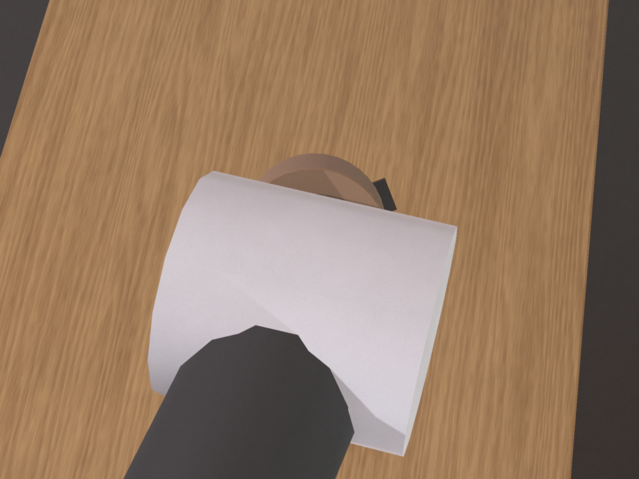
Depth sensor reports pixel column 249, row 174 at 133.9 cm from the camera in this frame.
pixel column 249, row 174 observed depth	133.9 cm
